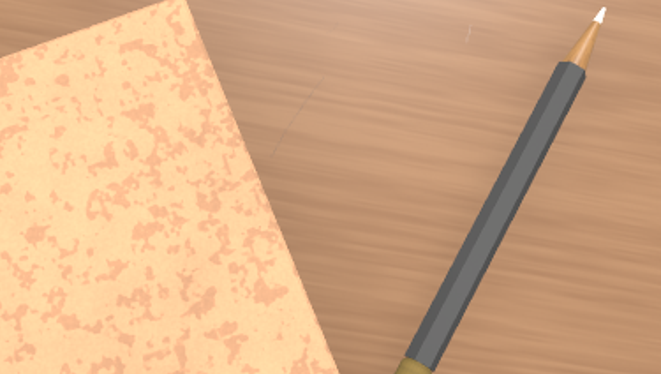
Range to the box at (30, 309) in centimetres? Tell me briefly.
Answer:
20.7cm from the camera.
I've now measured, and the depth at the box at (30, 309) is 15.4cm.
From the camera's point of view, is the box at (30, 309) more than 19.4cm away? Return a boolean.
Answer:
False
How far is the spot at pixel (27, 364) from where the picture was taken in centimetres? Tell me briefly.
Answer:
15.3cm from the camera.
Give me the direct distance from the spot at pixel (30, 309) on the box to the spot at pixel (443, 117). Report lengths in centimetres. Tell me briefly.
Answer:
8.3cm
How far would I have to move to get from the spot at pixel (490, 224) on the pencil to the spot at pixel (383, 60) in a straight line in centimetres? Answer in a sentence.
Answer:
It comes to 3.8cm.
